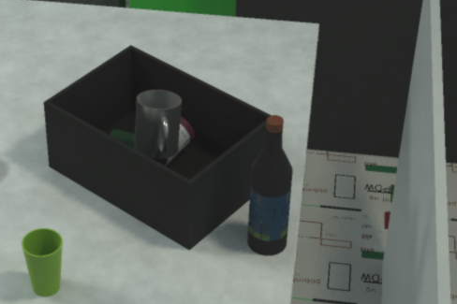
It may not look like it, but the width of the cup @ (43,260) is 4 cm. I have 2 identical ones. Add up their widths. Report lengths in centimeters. Going by the figure you gave, it's 8 cm.
